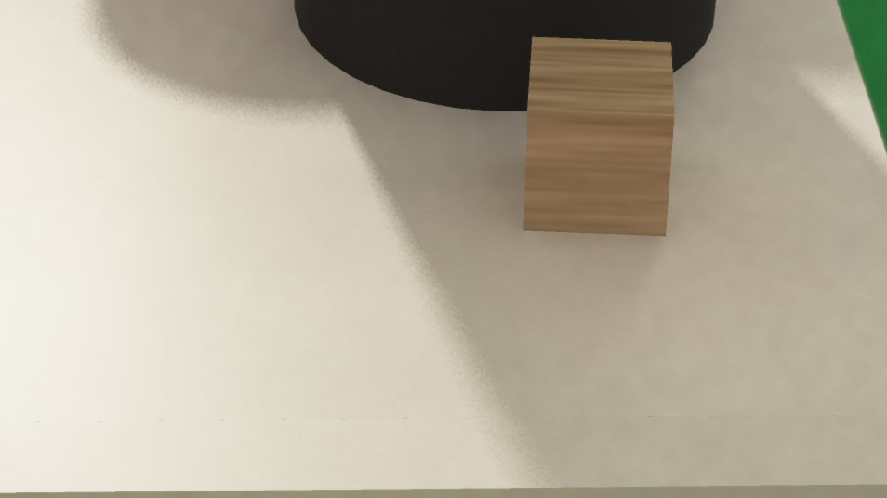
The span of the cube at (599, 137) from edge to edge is 0.022 metres.
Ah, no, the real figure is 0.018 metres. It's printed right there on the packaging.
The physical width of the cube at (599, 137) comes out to 0.018 metres.
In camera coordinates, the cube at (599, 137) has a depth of 0.264 metres.
